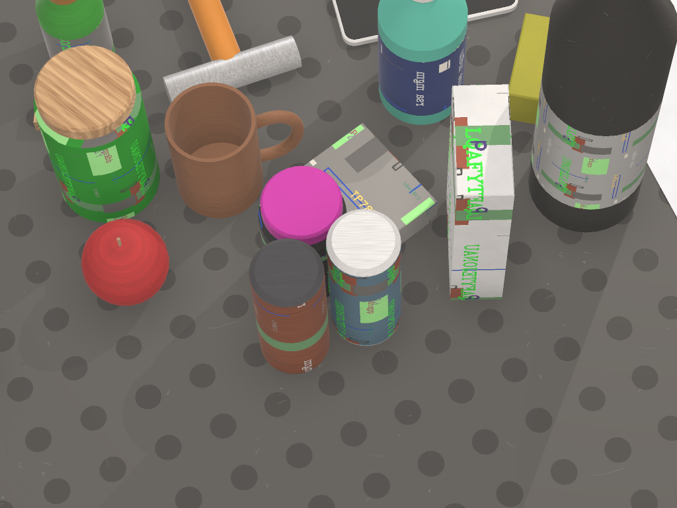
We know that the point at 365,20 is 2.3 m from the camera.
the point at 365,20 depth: 2.3 m.
